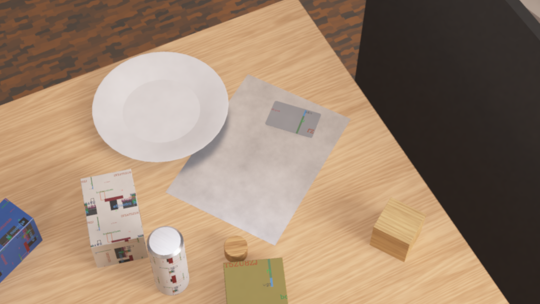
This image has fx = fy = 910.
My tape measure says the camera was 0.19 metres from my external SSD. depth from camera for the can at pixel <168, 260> 1.3 metres
